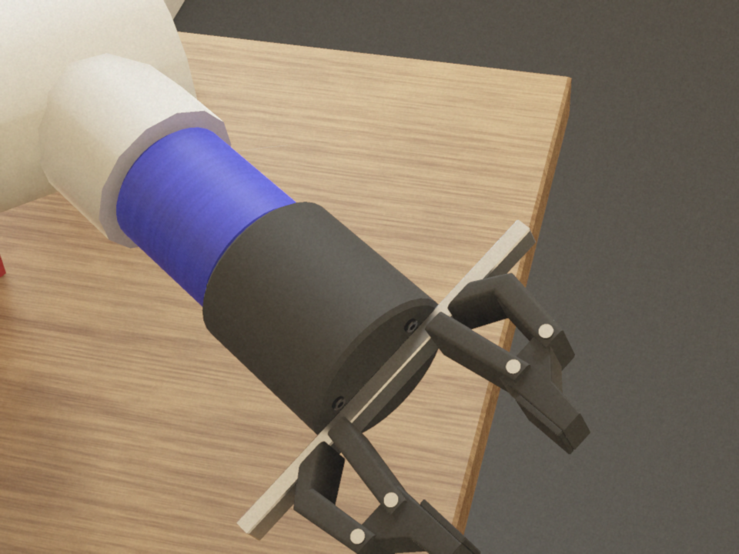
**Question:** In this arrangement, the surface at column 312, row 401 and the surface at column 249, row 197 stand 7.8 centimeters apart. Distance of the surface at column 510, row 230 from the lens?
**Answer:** The depth is 46.4 centimeters.

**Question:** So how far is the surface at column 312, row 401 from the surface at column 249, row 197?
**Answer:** The answer is 7.8 centimeters.

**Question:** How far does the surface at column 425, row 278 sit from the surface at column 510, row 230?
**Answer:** I get 22 centimeters.

